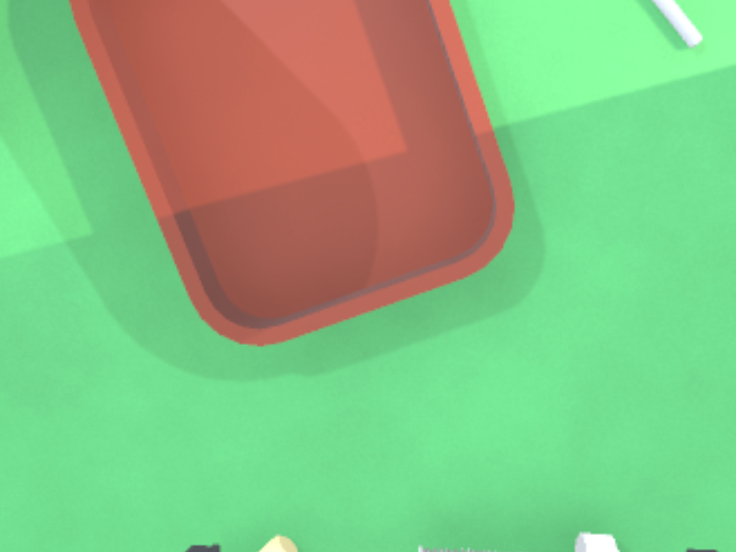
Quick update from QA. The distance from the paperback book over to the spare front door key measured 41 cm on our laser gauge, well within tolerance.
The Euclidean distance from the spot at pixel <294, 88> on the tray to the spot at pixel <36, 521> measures 13.2 cm.
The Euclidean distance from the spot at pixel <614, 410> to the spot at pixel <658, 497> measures 2.6 cm.
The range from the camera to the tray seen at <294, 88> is 18.4 cm.
